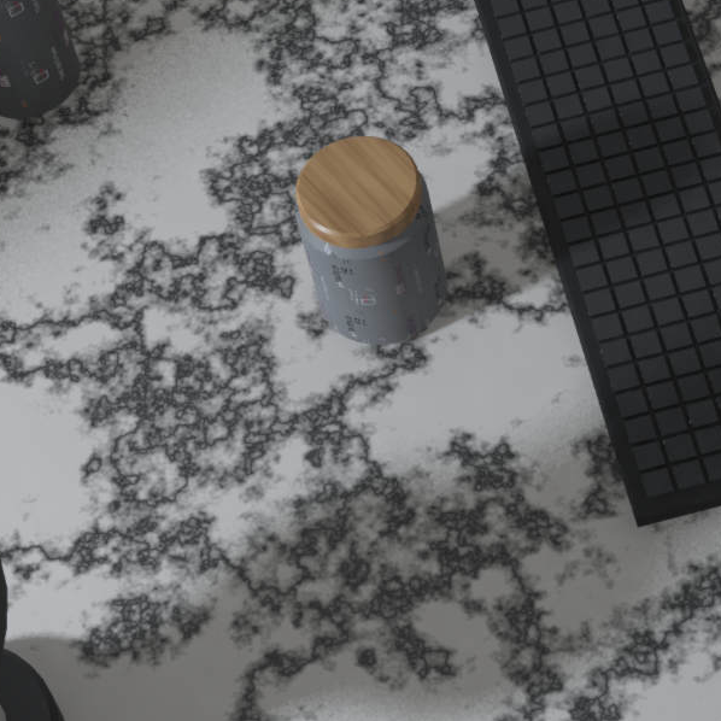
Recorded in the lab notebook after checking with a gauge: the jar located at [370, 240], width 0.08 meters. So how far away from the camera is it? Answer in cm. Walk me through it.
Real size = 8.0 cm, as given
Edge pixels: (306, 256), (434, 224)
Size in the image = √((434 - 306)² + (256 - 224)²) = 132 px
Focal length ≈ 2910 px
Depth = focal length × real size / size in the image = 2910 × 8.0 / 132 = 176.4 cm
